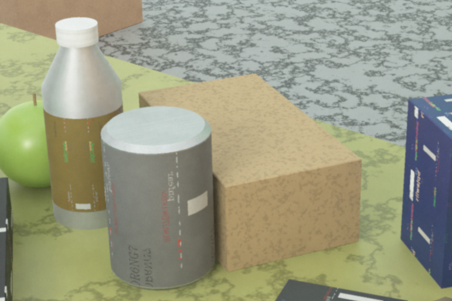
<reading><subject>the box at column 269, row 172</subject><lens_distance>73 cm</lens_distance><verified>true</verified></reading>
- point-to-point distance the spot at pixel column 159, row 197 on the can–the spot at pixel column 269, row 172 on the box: 8 cm
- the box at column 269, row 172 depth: 73 cm
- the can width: 7 cm
